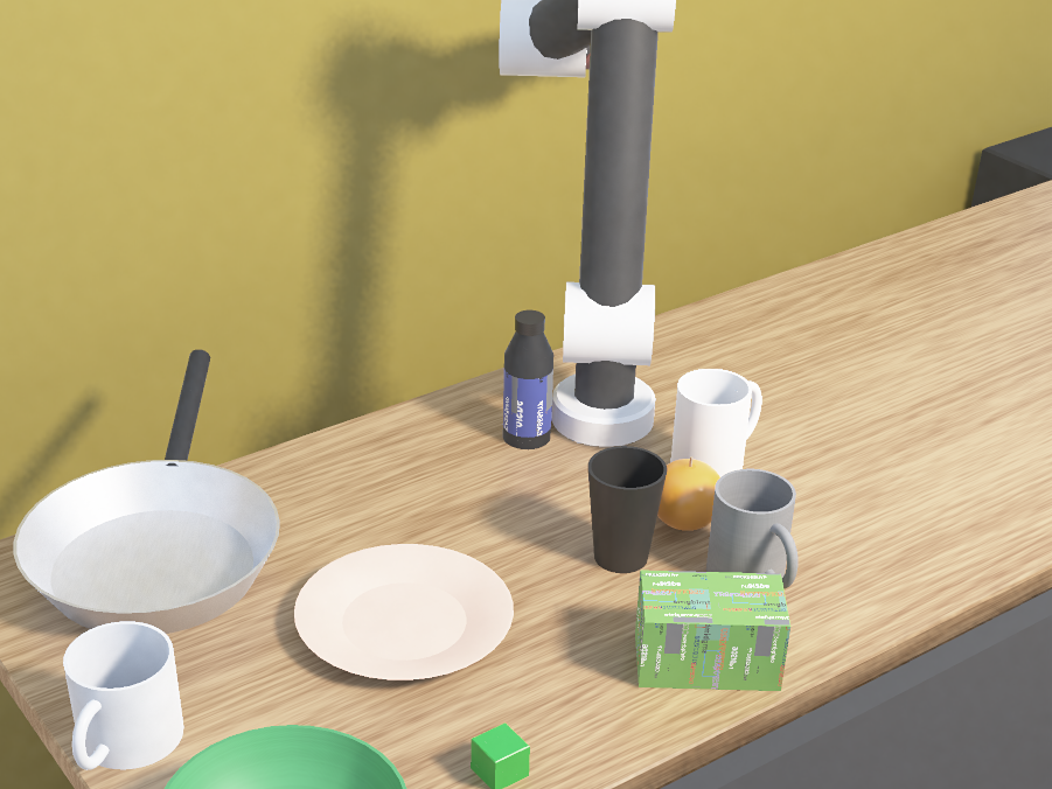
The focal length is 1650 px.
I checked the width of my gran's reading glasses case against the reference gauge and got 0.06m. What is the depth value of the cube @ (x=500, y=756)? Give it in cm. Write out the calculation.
Real span ≈ 4.9 cm
Endpoints: (473, 770), (526, 744)
Span in pixels = √((526 - 473)² + (770 - 744)²) = 59 px
Distance = focal length × real span / span in pixels = 1650 × 4.9 / 59 = 137.0 cm
